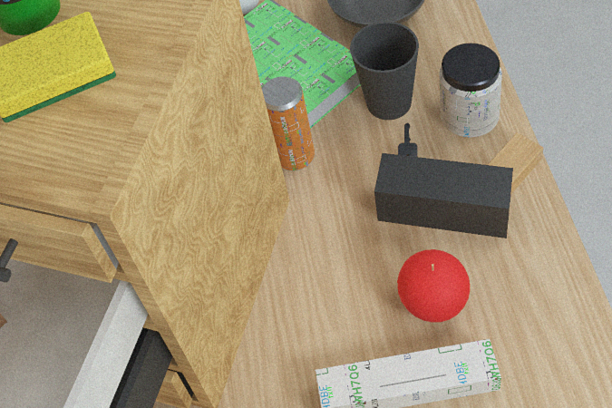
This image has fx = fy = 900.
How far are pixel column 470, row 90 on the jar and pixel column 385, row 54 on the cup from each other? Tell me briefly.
Around 14.4 cm, point to point.
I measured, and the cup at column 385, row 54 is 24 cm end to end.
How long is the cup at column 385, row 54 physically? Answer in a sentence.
It's 24 cm long.
